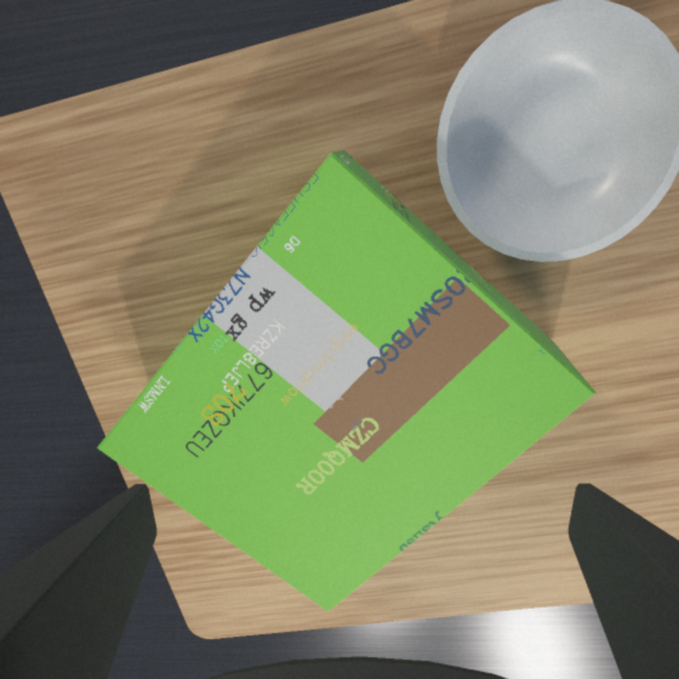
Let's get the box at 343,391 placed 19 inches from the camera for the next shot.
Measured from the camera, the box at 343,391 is 6.7 inches away.
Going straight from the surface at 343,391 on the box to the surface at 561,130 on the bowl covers 4.5 inches.
